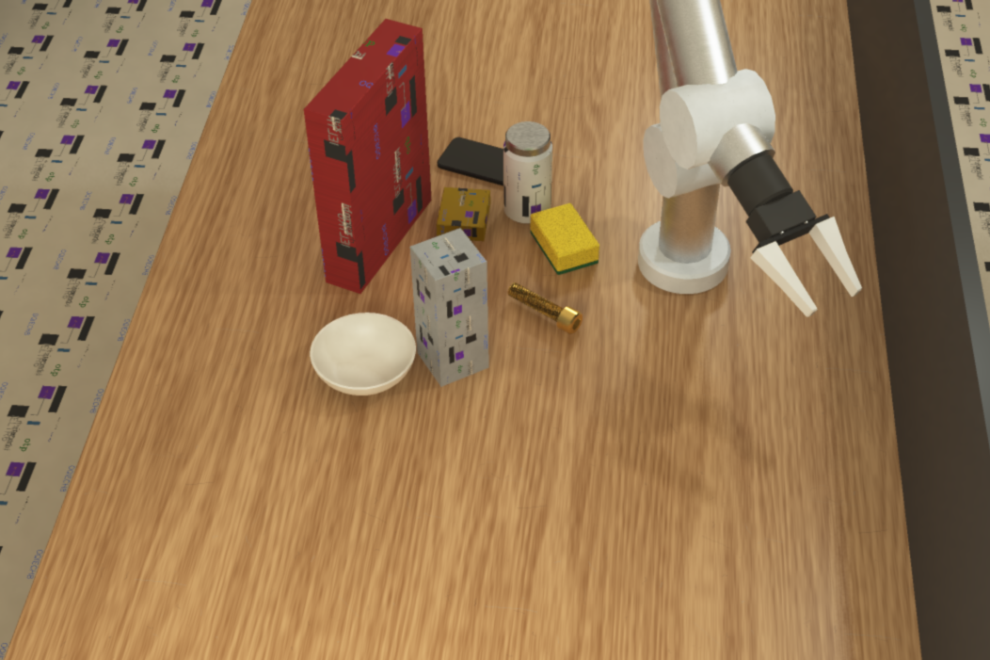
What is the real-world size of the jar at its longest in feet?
0.5

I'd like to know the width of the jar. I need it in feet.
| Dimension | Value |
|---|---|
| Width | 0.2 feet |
0.2

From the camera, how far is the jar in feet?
6.3

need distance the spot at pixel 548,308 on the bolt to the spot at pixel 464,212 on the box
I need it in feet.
0.7

